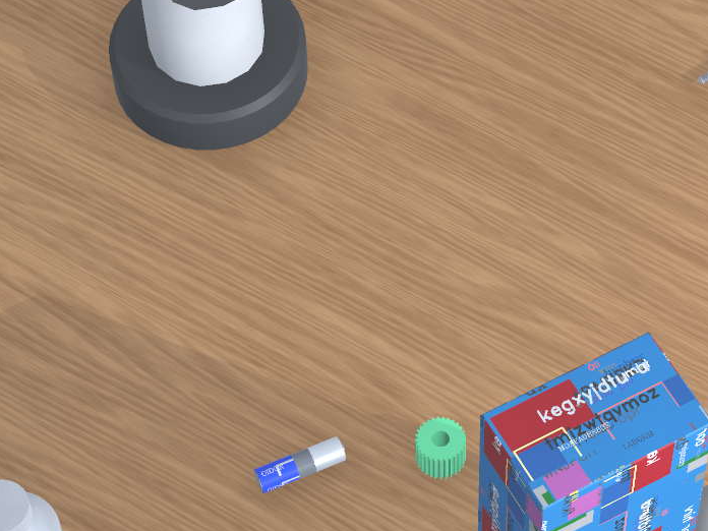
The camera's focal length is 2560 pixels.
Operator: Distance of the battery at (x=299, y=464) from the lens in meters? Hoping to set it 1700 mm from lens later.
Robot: 1.41 m.
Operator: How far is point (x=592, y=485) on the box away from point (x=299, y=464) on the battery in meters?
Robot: 0.25 m.
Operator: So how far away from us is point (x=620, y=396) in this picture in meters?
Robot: 1.23 m.
